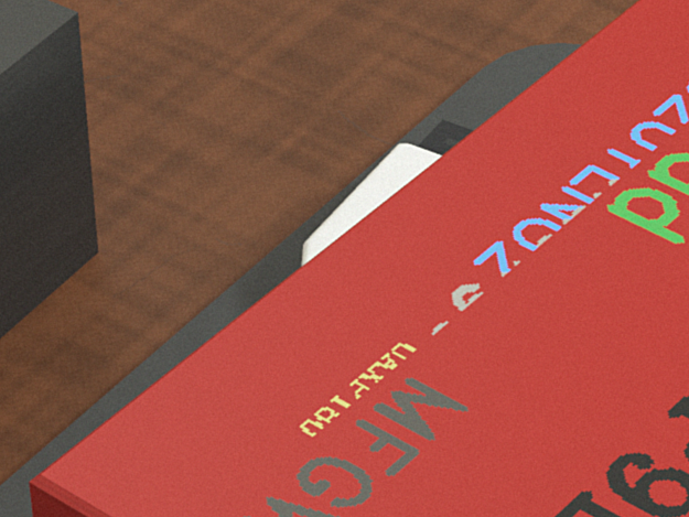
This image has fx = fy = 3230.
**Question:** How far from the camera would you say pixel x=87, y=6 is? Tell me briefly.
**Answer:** Looks like 500 mm.

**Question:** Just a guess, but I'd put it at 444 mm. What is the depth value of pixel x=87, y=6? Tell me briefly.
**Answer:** I'd estimate 500 mm.

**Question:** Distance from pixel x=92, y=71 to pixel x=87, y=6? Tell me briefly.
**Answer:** They're about 17 mm apart.

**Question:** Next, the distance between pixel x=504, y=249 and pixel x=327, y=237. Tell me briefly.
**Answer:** ~127 mm

